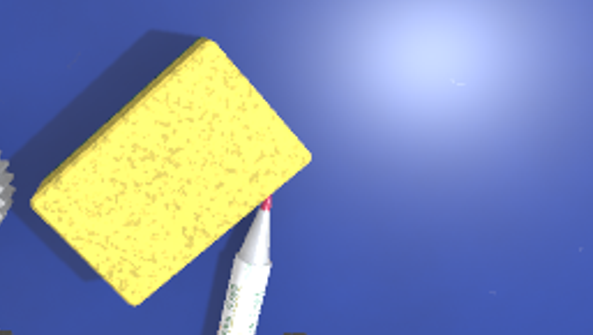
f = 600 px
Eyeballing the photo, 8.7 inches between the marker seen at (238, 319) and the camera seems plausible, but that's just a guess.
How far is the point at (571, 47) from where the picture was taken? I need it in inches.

13.1 inches.

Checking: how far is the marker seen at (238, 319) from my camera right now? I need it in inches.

12.2 inches.

